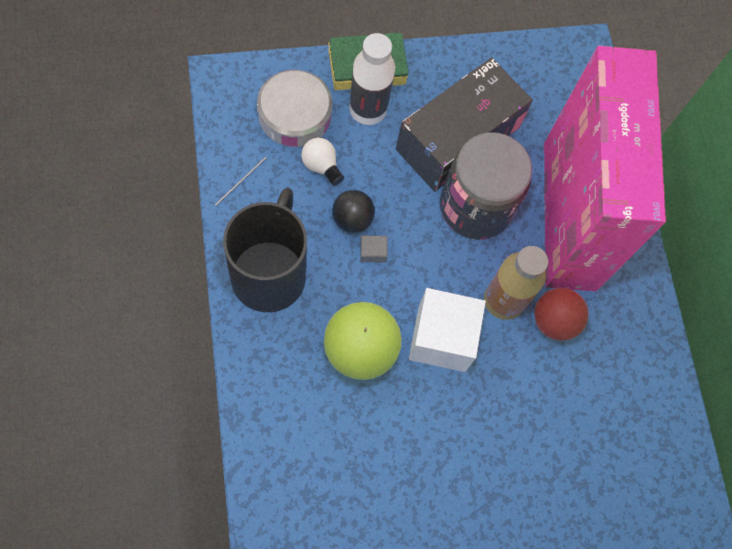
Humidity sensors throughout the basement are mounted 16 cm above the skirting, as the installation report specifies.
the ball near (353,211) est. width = 4.6 cm.
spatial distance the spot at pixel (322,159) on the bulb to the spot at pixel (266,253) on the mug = 12.1 cm.
